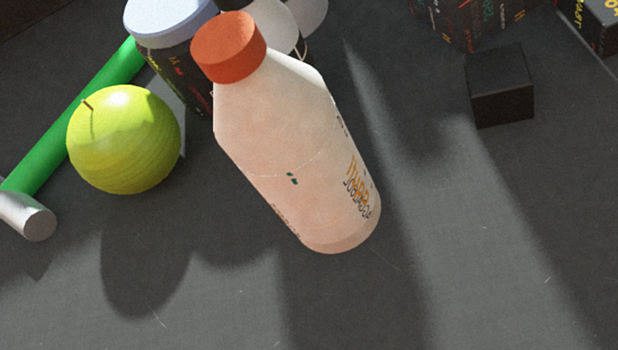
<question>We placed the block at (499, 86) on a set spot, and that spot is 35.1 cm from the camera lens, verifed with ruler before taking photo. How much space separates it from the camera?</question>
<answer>35.1 cm.</answer>
